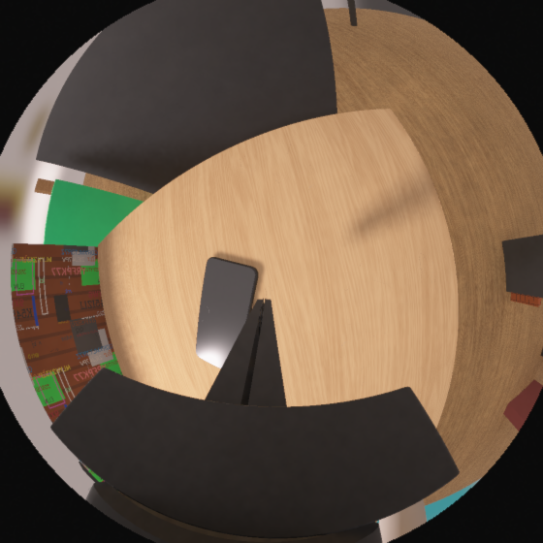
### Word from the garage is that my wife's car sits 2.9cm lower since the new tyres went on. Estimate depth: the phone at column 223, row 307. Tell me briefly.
22.5cm from the camera.

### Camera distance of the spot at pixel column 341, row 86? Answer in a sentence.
It's 76.2cm away.

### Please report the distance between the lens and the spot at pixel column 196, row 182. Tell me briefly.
Close to 24.7cm.

